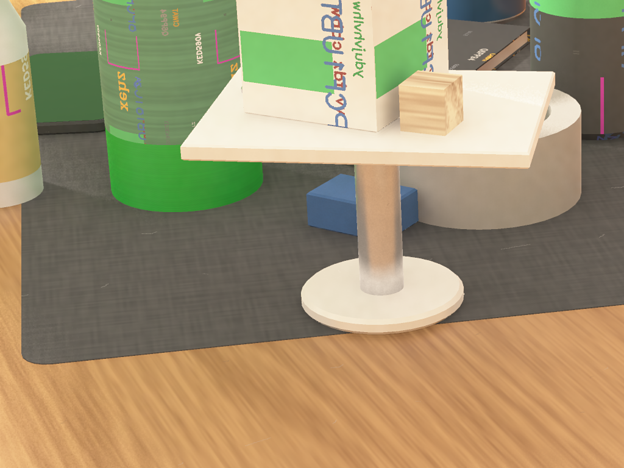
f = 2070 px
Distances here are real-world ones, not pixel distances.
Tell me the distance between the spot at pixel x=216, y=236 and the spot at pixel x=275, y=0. approximately 19.7 cm
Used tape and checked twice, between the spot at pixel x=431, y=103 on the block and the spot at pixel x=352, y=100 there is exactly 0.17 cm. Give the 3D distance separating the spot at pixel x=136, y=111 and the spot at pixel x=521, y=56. approximately 34.2 cm
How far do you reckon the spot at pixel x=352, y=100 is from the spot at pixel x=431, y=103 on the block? It looks closer to 3.8 cm, so I'd double-check that 0.17 cm.
